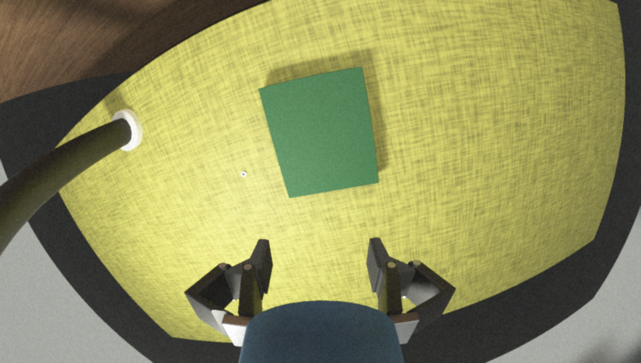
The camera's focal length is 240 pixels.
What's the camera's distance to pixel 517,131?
39 cm

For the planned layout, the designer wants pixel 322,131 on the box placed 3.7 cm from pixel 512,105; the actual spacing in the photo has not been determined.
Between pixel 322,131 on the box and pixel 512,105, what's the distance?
39 cm

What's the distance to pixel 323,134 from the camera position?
37.7 cm

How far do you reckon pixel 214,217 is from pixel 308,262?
23.8 cm

